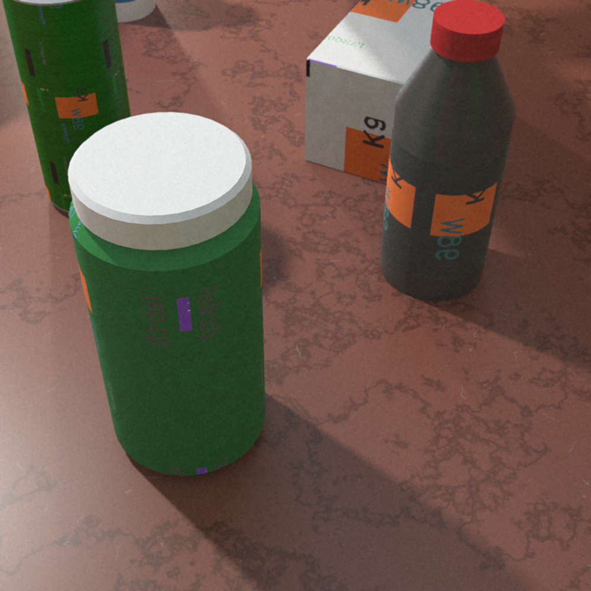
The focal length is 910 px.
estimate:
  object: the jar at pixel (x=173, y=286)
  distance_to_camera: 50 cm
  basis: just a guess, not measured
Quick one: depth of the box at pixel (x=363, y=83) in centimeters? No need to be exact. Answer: 50
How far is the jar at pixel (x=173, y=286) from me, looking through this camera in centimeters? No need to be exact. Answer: 31
